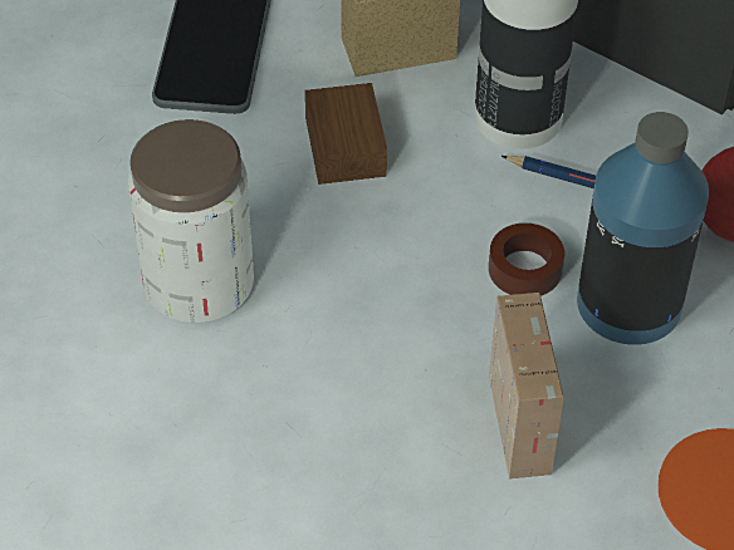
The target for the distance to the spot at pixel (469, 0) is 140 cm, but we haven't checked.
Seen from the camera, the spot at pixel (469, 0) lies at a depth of 138 cm.
